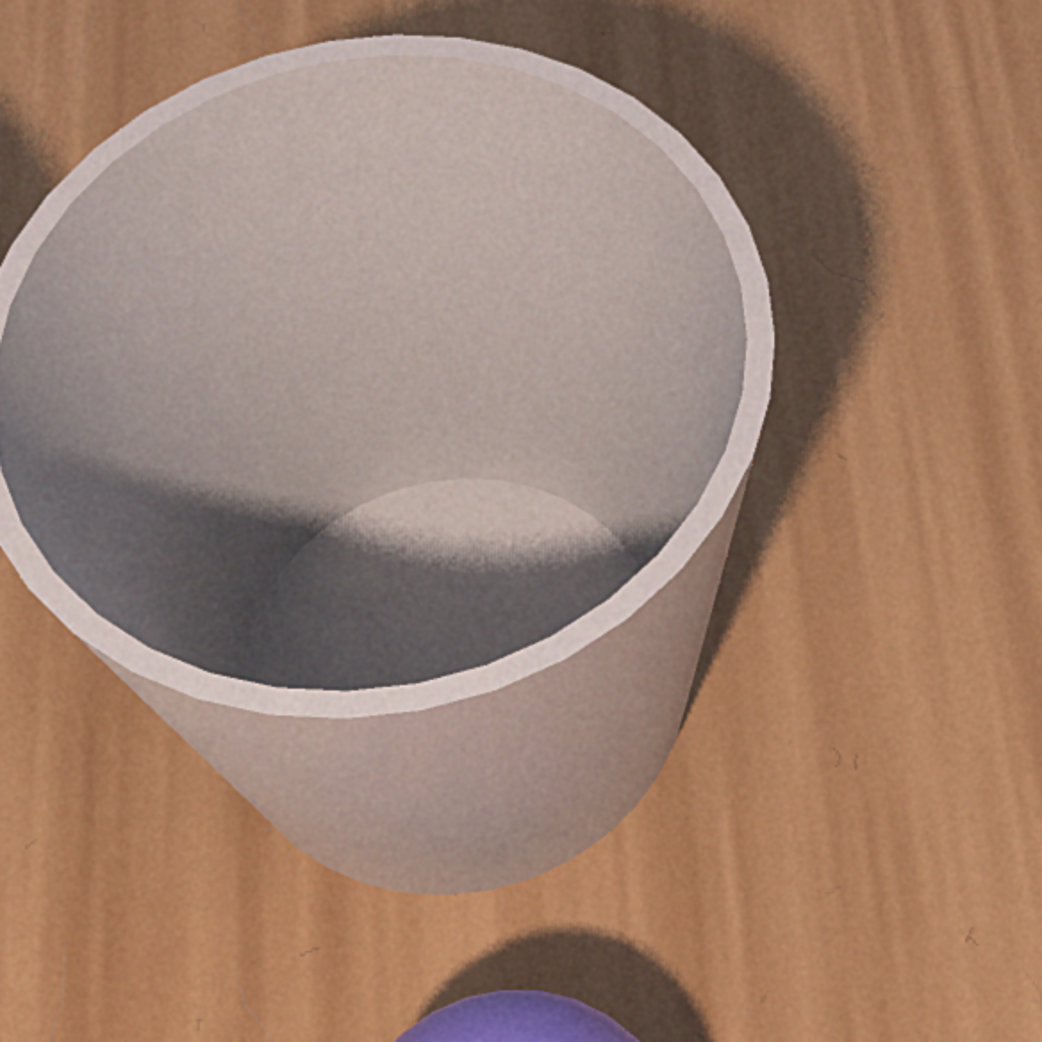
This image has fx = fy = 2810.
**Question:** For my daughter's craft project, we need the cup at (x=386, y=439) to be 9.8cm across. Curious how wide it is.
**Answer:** Approximately 9.2cm.

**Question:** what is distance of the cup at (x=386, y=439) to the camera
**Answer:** About 37.6cm from the camera.

